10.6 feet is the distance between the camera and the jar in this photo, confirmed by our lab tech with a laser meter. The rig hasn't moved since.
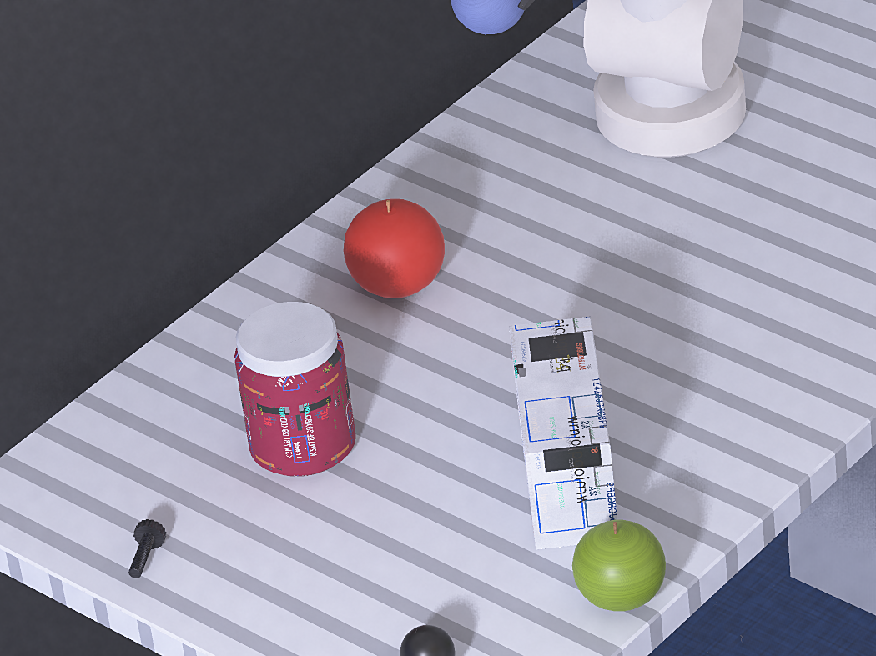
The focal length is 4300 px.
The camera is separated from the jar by 10.6 feet.
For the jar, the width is 0.3 feet.
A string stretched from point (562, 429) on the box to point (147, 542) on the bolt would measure 1.1 feet.
